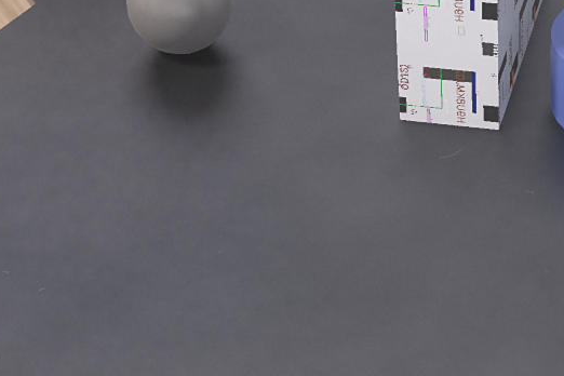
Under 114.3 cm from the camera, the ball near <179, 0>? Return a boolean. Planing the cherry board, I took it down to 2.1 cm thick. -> false
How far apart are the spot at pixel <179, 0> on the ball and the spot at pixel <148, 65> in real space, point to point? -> about 5.7 cm
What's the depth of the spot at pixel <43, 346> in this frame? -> about 119.4 cm
